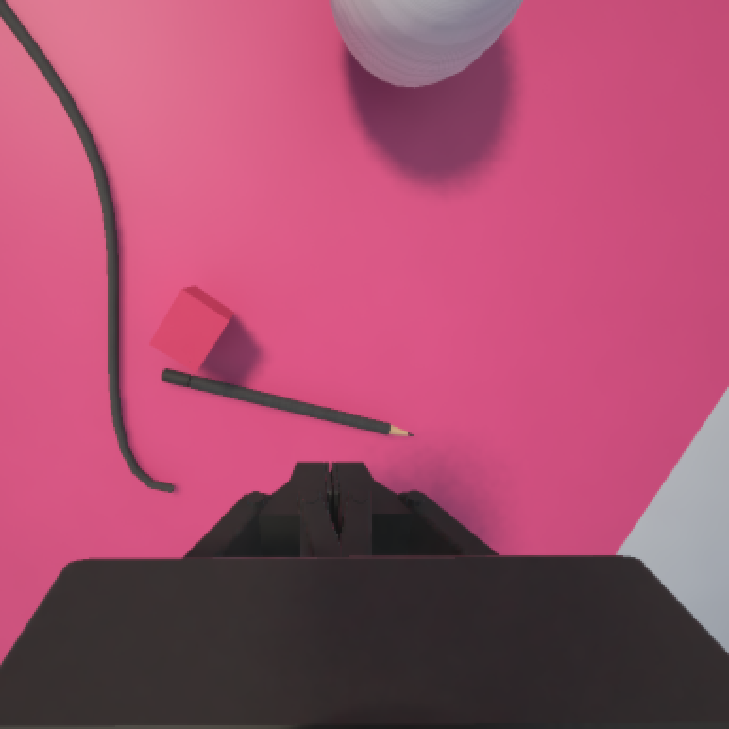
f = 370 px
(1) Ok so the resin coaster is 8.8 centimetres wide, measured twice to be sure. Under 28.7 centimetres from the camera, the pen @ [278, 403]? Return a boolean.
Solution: true
